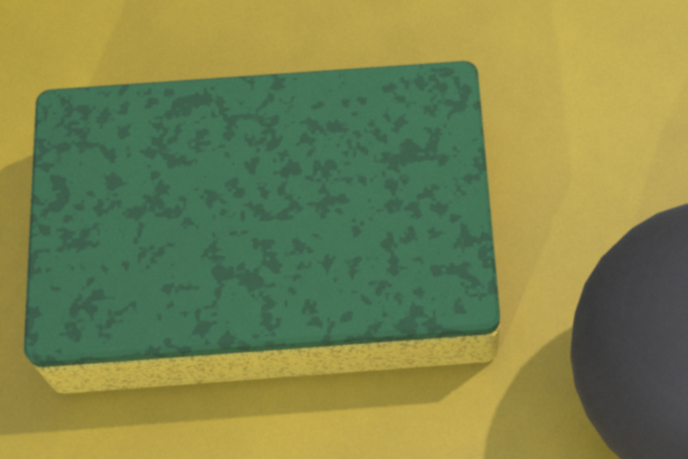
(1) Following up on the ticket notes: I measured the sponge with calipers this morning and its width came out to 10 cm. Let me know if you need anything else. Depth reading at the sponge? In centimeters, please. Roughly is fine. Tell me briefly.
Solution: The range from the camera to the sponge is 47 cm.
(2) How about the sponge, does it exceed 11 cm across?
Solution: no
